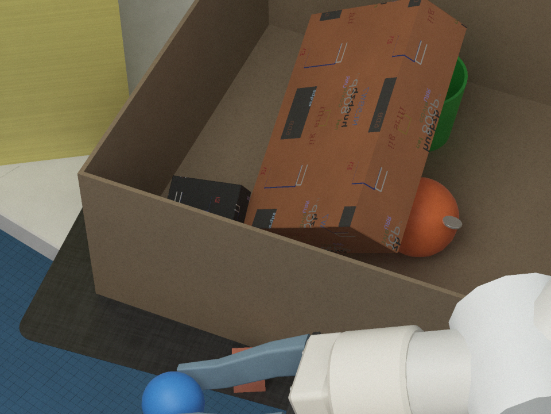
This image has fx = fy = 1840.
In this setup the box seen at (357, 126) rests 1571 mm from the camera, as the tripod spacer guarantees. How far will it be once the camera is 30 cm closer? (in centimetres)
It works out to 127.1 cm.
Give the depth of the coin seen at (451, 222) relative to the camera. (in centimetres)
161.1 cm.
